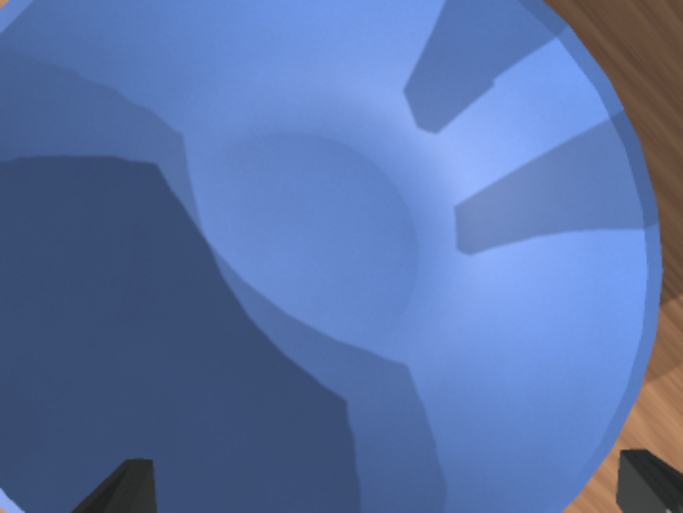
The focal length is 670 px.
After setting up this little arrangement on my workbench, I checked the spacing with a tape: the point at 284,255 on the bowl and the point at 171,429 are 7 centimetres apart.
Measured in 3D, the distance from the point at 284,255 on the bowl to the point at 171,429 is 7 centimetres.
